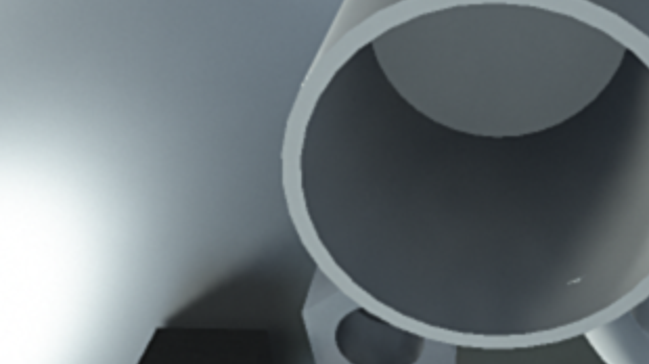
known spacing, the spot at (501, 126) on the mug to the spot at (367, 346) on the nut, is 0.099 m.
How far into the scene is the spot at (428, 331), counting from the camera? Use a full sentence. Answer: Relative to the camera, the spot at (428, 331) sits at a depth of 0.191 m.
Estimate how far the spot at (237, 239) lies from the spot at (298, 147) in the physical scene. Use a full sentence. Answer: The direct distance between the spot at (298, 147) and the spot at (237, 239) works out to 0.147 m.
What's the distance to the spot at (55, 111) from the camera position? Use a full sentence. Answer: Seen from the camera, the spot at (55, 111) lies at a depth of 0.299 m.
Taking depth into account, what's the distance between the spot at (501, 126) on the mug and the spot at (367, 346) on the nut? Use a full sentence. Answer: The Euclidean distance from the spot at (501, 126) on the mug to the spot at (367, 346) on the nut measures 0.099 m.
